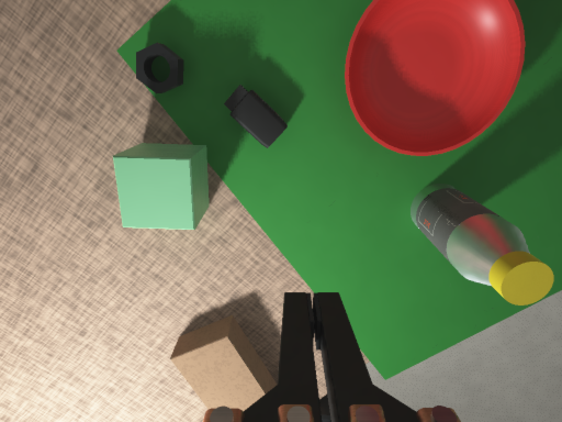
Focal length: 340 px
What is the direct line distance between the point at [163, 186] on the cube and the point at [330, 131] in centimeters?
14.7

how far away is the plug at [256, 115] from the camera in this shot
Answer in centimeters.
27.7

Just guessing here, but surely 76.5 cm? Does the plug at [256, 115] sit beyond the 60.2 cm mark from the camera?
No

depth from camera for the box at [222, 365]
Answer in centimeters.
34.8

